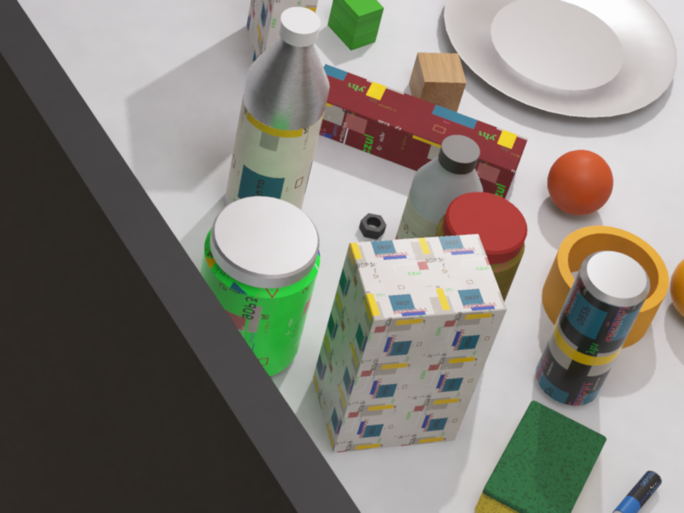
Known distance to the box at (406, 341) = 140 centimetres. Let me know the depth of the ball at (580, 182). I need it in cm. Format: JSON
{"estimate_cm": 172.2}

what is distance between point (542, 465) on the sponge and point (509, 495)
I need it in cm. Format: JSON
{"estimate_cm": 4.9}

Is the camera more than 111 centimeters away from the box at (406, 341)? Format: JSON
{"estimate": true}

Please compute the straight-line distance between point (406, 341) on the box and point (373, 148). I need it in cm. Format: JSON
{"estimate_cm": 41.8}

